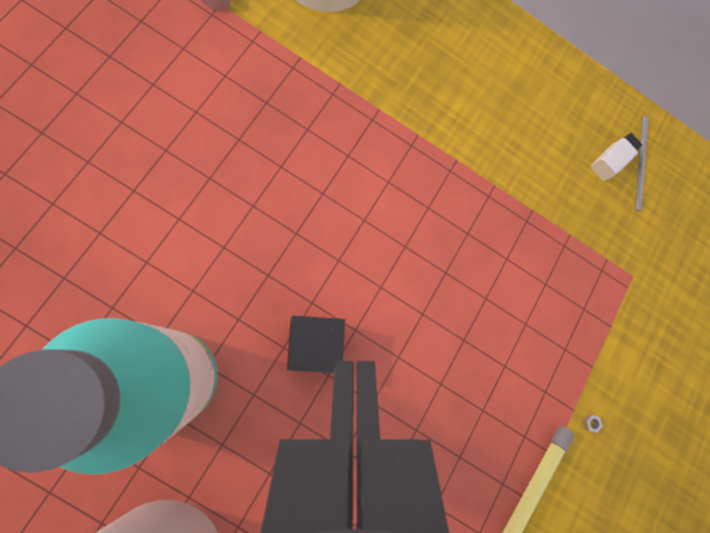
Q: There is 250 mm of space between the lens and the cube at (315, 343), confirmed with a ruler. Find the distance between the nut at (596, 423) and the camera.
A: 298 mm
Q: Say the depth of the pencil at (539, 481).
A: 277 mm
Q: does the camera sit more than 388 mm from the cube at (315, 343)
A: no
